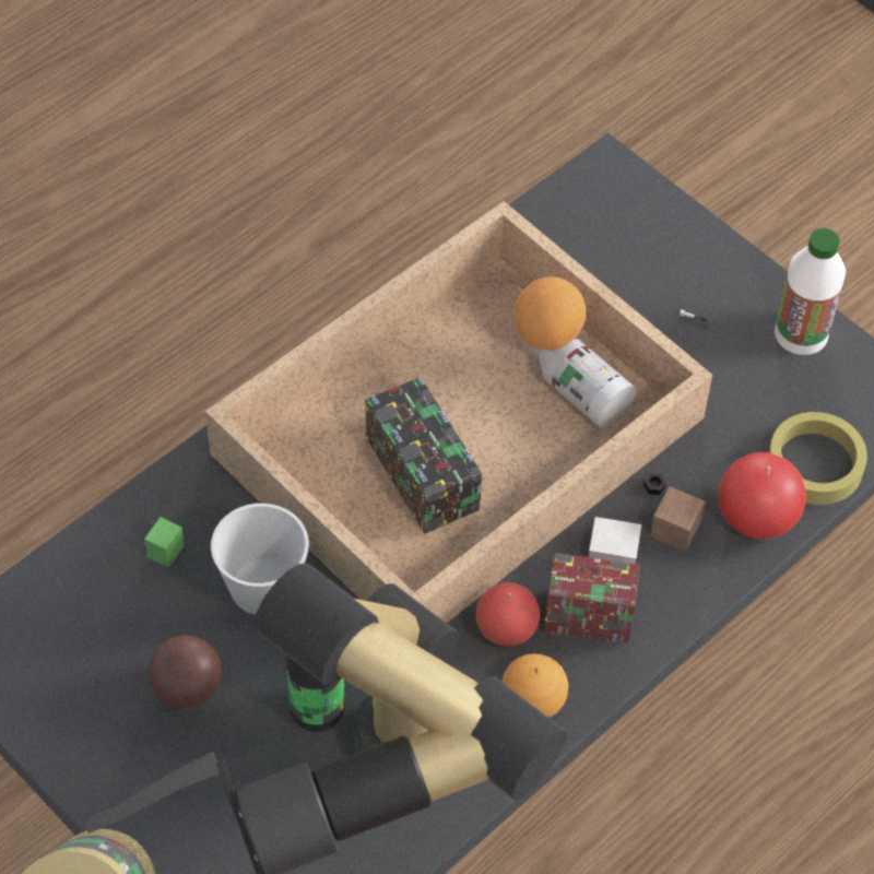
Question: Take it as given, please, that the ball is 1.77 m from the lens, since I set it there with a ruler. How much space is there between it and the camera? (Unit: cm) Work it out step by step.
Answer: Depth ~ 177.0 cm (given)
Answer: 177.0 cm
